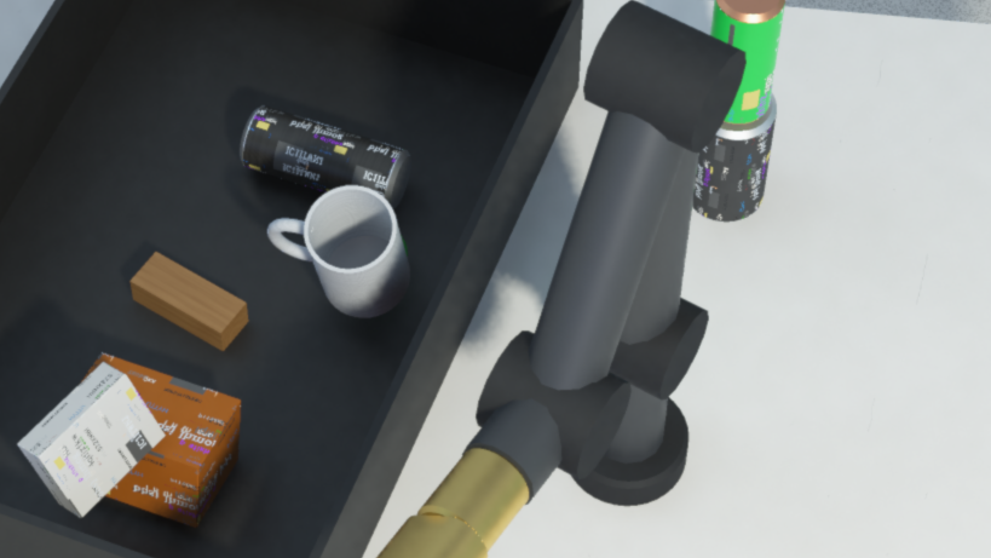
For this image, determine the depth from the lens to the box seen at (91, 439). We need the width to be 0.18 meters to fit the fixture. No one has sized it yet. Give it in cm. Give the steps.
Physical size ≈ 9.1 cm
Edges: (46, 483), (137, 394)
Apparent size = √((137 − 46)² + (483 − 394)²) = 127 px
Focal length ≈ 2700 px
Distance = focal length × physical size / apparent size = 2700 × 9.1 / 127 = 193.5 cm
